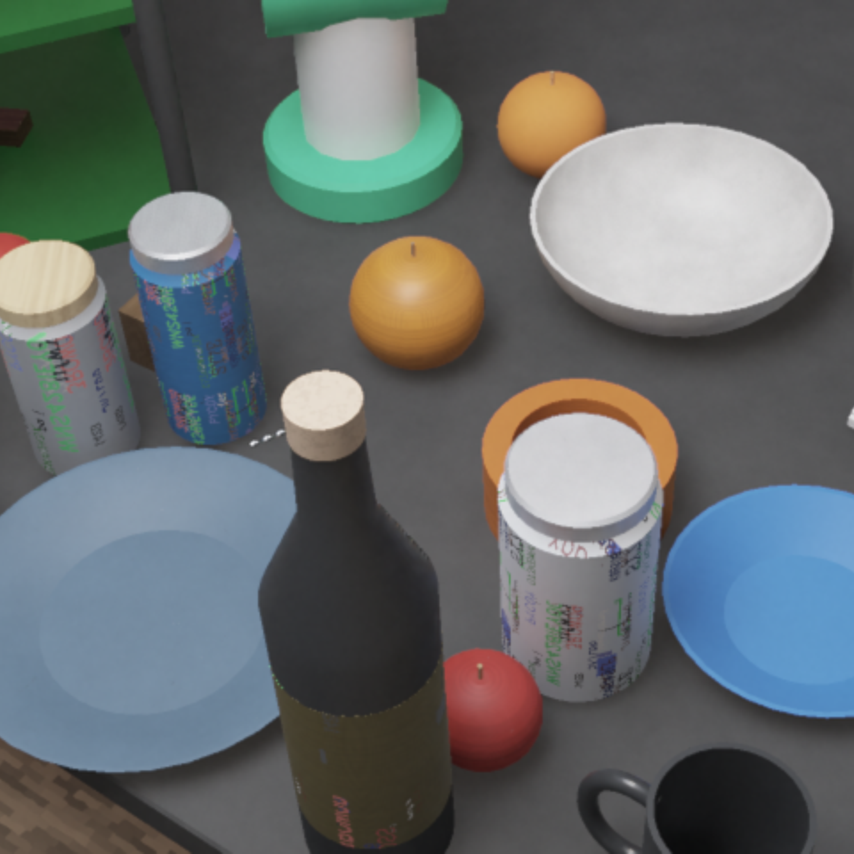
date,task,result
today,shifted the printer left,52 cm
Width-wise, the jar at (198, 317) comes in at 6 cm.
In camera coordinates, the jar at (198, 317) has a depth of 93.1 cm.
